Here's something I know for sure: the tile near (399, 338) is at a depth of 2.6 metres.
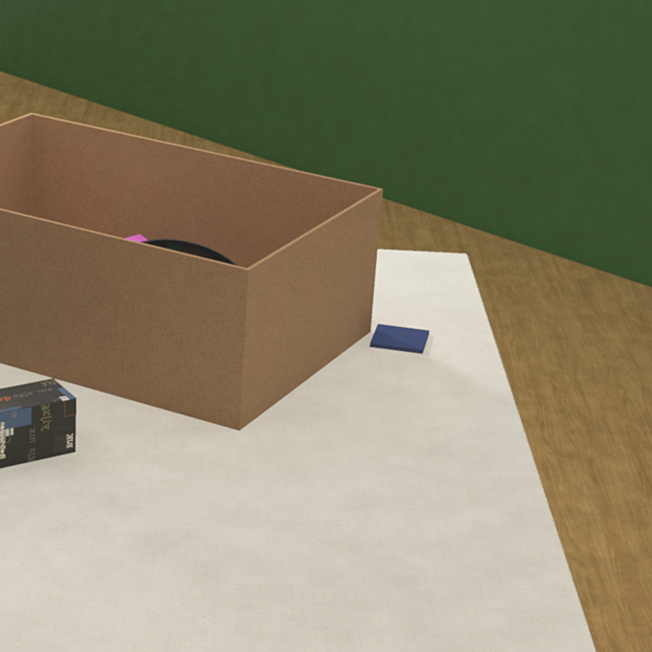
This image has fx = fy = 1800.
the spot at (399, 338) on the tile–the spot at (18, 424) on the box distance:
0.66 metres
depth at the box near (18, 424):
2.15 metres
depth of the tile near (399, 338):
2.6 metres
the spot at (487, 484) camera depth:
2.21 metres
